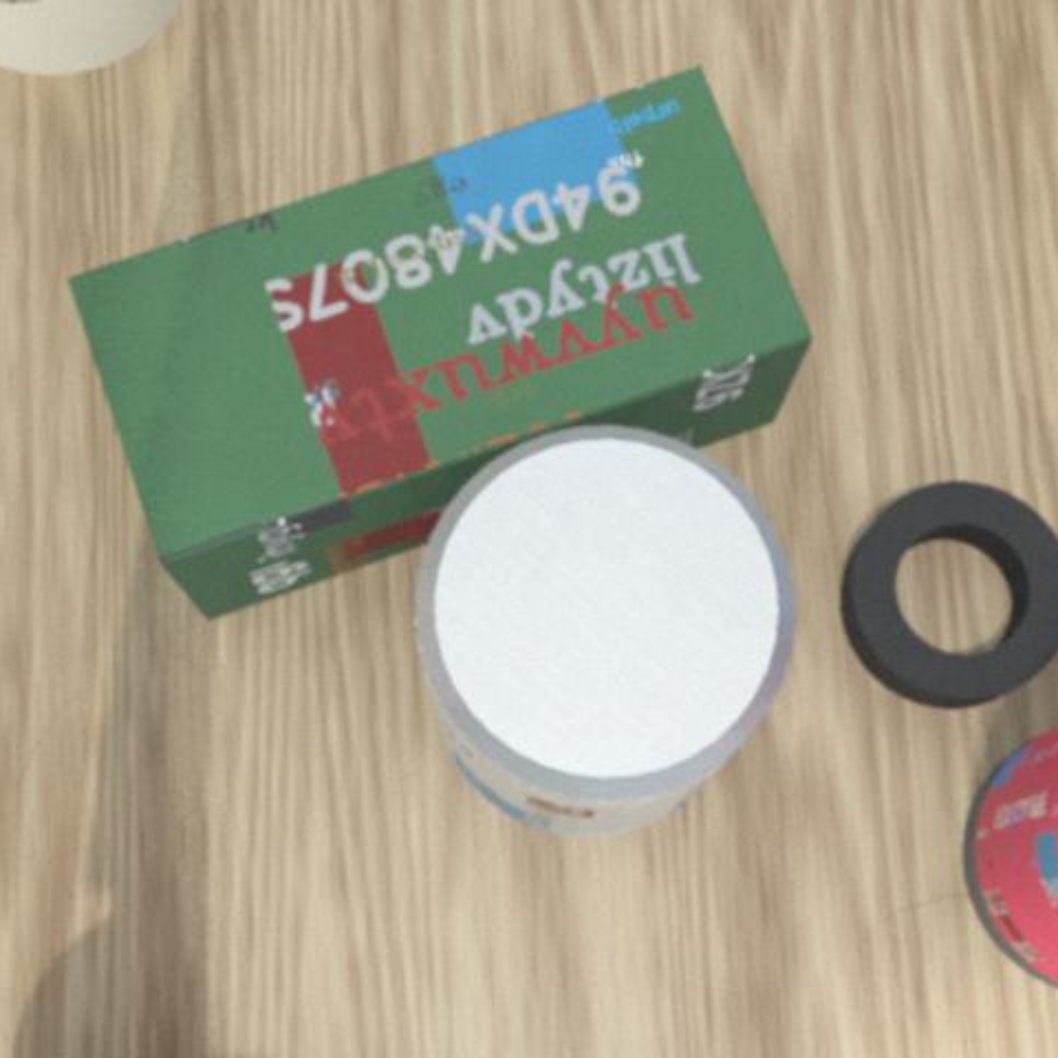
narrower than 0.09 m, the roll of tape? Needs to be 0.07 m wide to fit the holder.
yes
